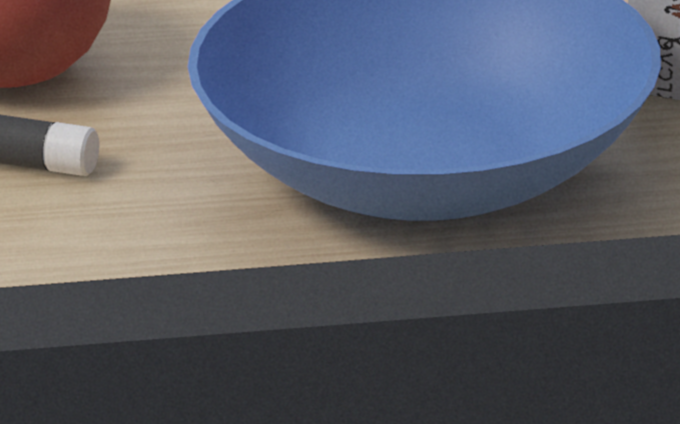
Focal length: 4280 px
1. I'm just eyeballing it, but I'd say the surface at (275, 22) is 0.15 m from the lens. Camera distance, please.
1.48 m
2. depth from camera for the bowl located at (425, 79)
1.49 m
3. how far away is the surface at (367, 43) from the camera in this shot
1.5 m
